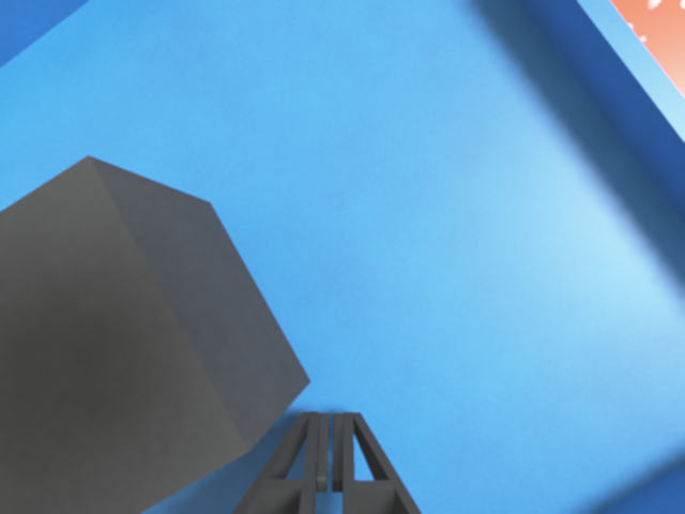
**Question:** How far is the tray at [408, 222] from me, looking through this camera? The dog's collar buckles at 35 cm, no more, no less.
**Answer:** approximately 12.5 cm

